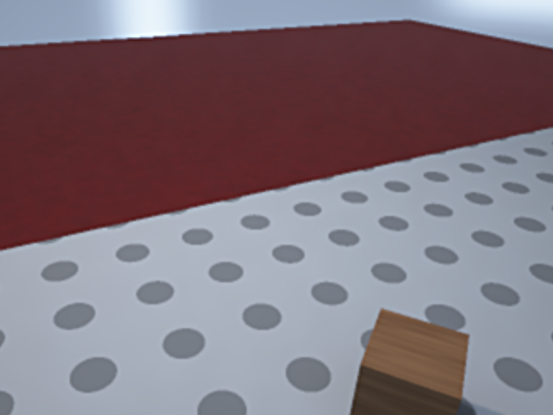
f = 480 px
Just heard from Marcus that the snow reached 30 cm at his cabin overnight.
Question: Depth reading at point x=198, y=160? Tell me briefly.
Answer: Point x=198, y=160 sits about 202 cm away.

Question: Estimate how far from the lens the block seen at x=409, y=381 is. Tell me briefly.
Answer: That's 18.5 cm.

